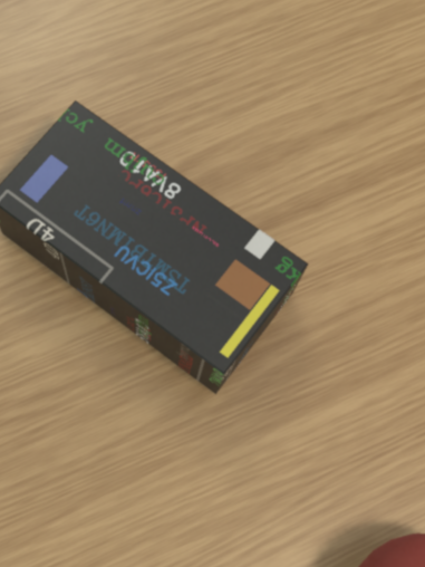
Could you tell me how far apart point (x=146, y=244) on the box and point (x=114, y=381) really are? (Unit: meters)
0.073m

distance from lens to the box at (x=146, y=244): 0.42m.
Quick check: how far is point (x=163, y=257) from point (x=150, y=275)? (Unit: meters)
0.011m

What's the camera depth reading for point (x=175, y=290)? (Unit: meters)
0.414m

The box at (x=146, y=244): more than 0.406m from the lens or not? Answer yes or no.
yes

